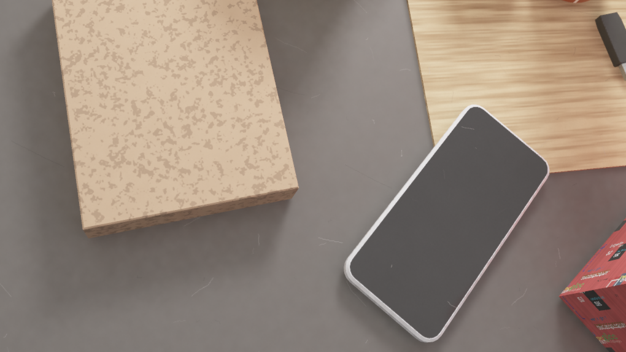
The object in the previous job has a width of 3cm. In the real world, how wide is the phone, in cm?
6.9cm
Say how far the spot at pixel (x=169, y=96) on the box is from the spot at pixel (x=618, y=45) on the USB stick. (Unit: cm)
31.3cm
